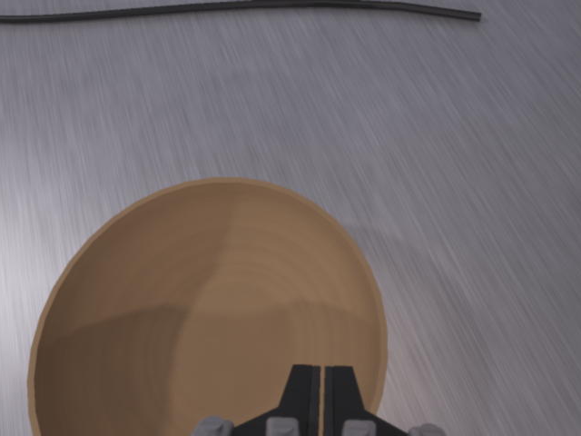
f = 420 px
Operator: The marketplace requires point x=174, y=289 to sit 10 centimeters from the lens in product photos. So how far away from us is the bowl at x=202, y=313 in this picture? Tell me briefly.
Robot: I'd estimate 23 centimeters.
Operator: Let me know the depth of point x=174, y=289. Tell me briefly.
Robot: Roughly 23.5 centimeters from the viewpoint.
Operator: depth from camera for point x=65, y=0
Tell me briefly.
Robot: It's roughly 34.4 centimeters from the lens.
